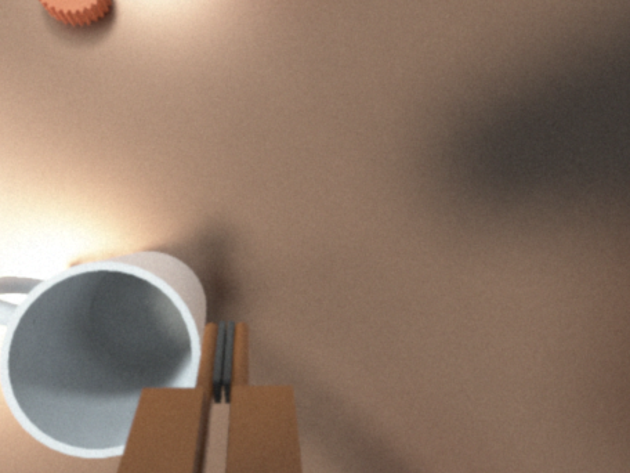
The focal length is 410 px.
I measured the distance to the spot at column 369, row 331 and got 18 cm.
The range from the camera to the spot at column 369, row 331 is 18 cm.
